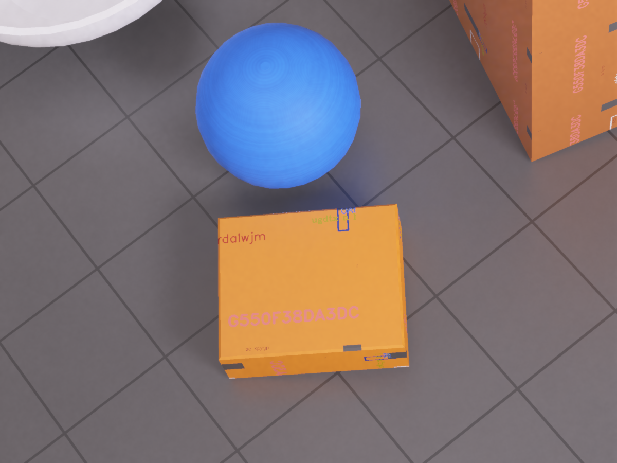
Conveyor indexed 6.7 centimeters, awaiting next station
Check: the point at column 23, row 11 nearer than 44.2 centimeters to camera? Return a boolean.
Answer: false
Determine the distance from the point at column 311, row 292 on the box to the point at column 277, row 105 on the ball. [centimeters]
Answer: Going straight from the point at column 311, row 292 on the box to the point at column 277, row 105 on the ball covers 6.2 centimeters.
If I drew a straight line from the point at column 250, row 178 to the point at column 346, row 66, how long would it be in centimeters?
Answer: In the real scene, the point at column 250, row 178 and the point at column 346, row 66 are separated by 5 centimeters, point to point.
